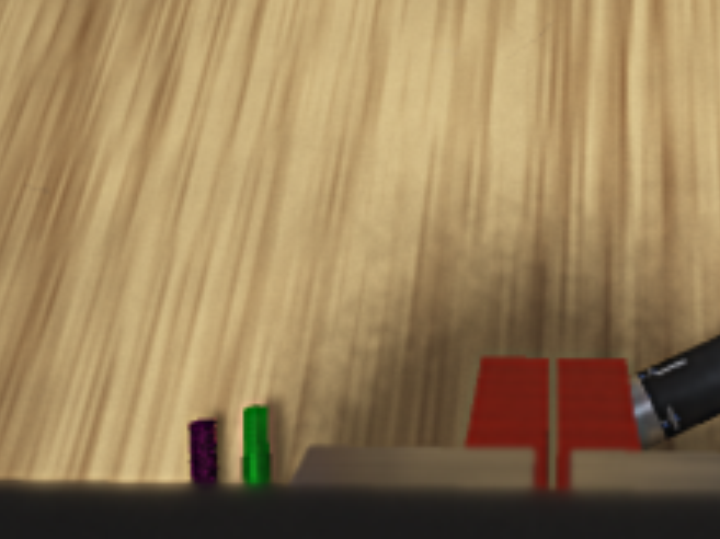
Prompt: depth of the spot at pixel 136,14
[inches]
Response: 10.7 in

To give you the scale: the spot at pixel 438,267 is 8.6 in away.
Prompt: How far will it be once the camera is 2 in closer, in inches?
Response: 6.6 in

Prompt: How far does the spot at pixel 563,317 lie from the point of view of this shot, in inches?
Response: 8 in

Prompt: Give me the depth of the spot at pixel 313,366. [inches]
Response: 8.7 in

